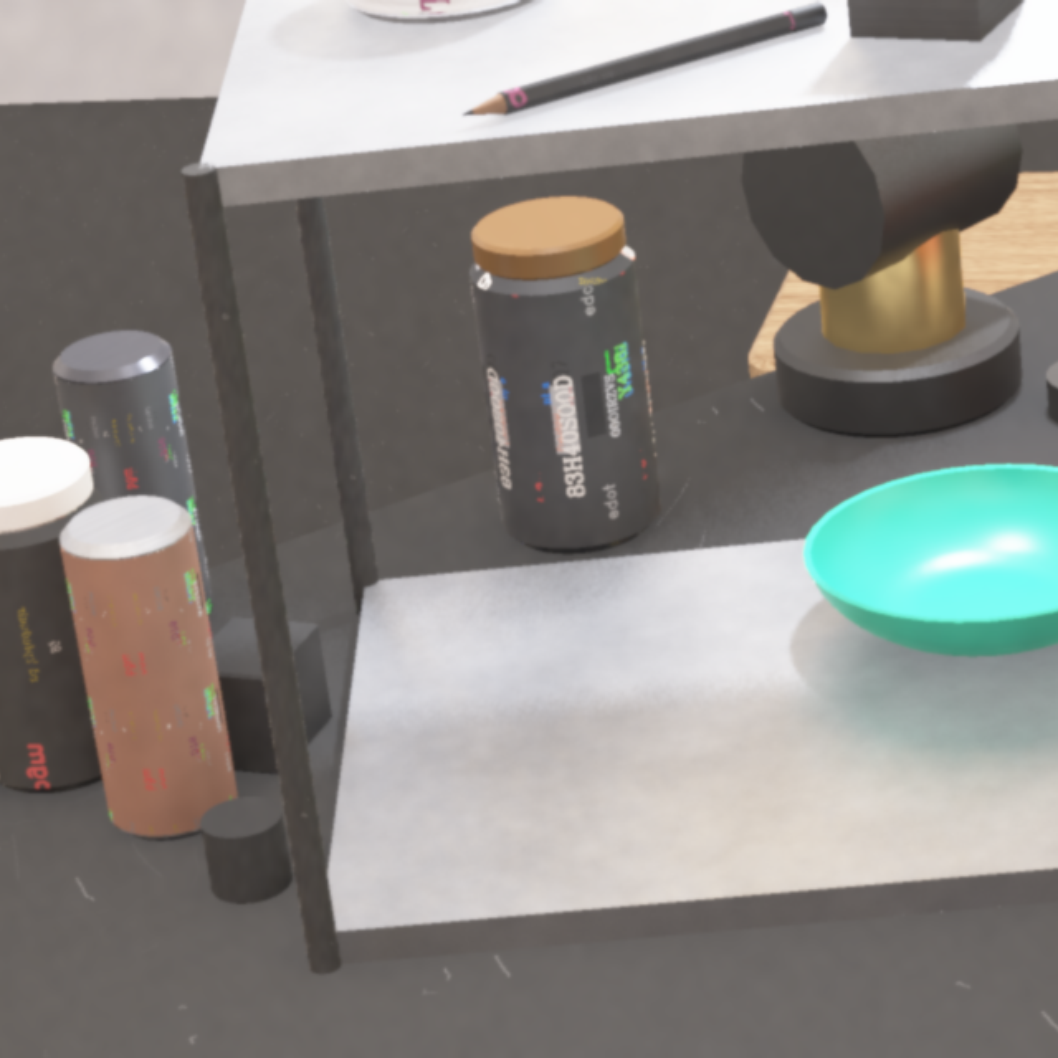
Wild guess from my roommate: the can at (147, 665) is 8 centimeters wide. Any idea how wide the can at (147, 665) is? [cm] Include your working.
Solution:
Distance from the camera ≈ 154.3 cm
Opposite edges: (85, 680), (213, 657)
Apparent size = √((213 - 85)² + (680 - 657)²) = 130 px
Focal length ≈ 3850 px
Physical size = distance from the camera × apparent size / focal length = 154.3 × 130 / 3850 = 5.2 cm
